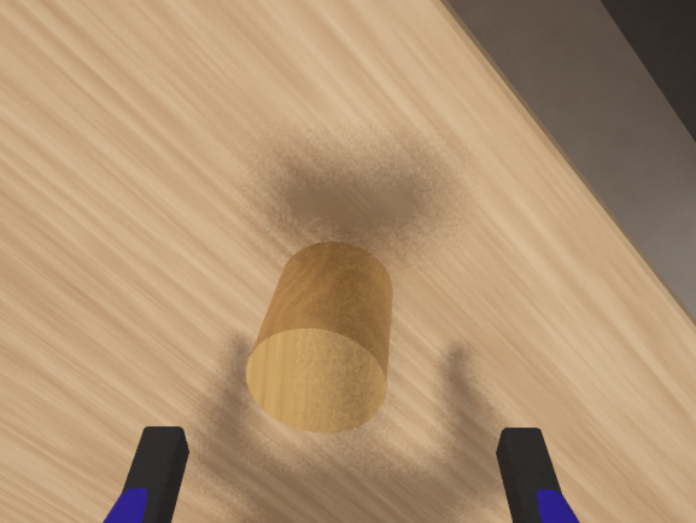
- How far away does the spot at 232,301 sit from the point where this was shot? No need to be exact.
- About 9in.
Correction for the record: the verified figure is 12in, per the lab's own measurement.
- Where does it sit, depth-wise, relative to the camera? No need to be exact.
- 12in.
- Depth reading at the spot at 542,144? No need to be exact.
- About 9in.
